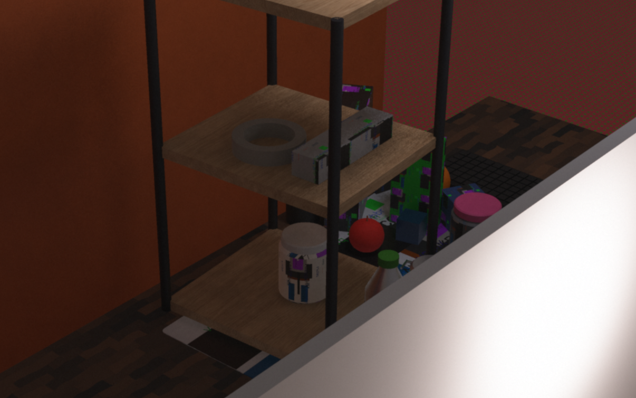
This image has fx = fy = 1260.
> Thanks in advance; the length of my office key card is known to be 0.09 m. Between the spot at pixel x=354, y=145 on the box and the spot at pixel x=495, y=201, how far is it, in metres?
~0.35 m
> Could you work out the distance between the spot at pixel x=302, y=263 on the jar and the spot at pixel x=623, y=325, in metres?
~0.52 m
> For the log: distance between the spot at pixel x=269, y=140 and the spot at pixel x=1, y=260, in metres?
~0.59 m
